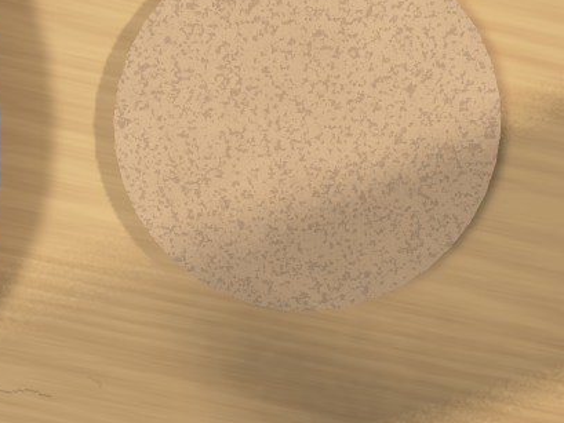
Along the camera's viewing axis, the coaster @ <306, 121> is 17.8 cm out.
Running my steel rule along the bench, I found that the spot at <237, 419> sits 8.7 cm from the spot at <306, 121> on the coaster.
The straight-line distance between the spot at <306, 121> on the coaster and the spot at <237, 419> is 8.7 cm.
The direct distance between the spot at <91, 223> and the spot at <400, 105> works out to 8 cm.
